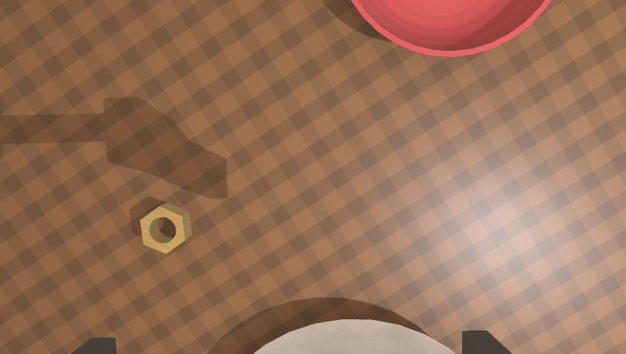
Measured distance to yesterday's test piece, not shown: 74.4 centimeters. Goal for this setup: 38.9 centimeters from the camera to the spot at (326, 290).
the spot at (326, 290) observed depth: 24.7 centimeters
